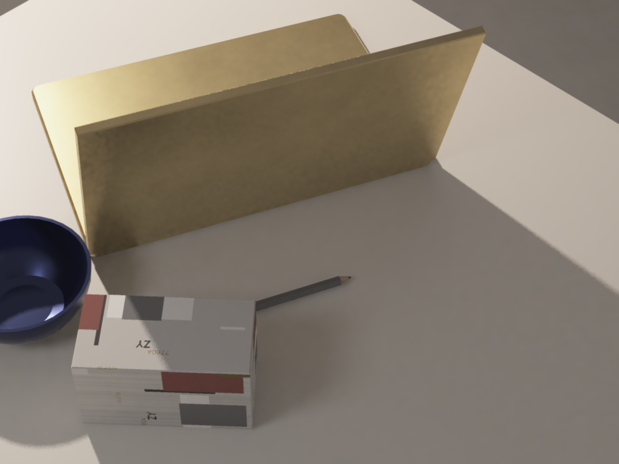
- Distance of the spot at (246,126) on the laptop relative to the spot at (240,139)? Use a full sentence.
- Measured point to point, the spot at (246,126) on the laptop and the spot at (240,139) are 0.019m apart.
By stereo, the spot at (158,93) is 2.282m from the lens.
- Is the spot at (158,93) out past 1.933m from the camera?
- Yep.
